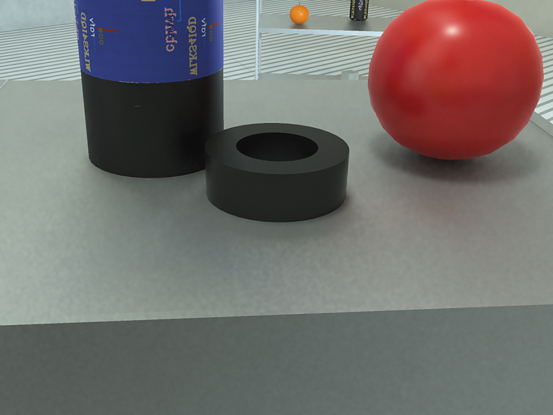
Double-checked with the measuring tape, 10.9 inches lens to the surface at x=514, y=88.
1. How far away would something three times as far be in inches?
32.7
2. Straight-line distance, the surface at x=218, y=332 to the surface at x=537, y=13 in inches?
133.8
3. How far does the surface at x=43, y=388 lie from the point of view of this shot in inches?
8
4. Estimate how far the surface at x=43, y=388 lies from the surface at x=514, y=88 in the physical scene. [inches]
8.1
